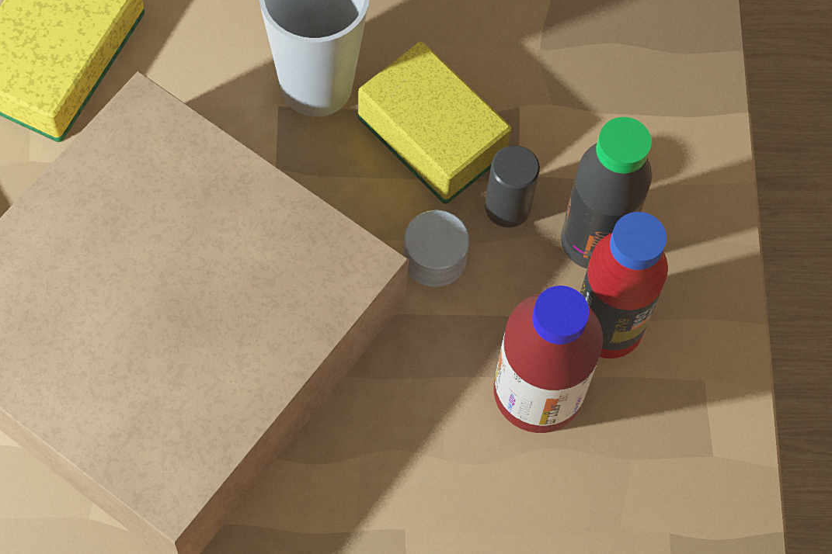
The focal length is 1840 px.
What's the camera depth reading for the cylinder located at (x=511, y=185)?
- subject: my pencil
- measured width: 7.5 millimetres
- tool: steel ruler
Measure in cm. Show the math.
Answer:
True span ≈ 2.9 cm
Opposite edges: (489, 181), (534, 191)
Apparent span = √((534 - 489)² + (191 - 181)²) = 46 px
Depth = focal length × true span / apparent span = 1840 × 2.9 / 46 = 116.0 cm
